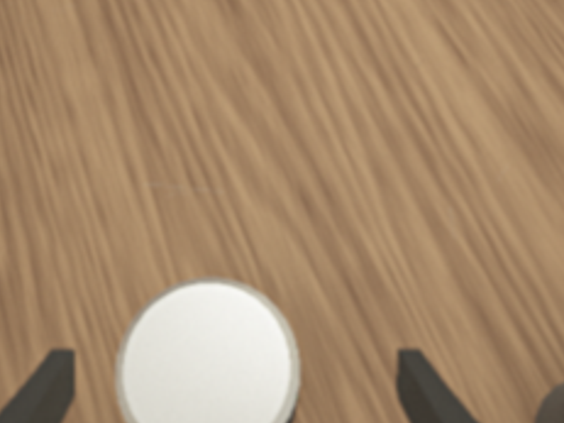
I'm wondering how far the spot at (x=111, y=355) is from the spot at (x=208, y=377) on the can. About 0.131 m, straight-line.
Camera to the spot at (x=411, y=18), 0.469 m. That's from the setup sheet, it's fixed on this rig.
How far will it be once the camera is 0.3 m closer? That comes to 0.169 m.
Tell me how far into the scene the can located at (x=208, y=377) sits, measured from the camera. The depth is 0.279 m.
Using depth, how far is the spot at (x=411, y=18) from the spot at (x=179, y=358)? I get 0.295 m.
